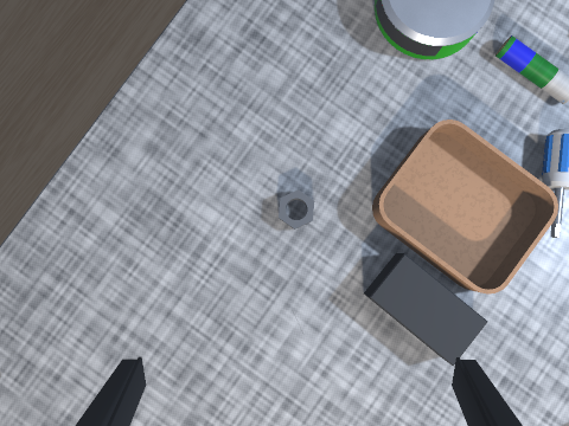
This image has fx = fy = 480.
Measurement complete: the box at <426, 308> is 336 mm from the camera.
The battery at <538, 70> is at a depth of 360 mm.
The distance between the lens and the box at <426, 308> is 336 mm.
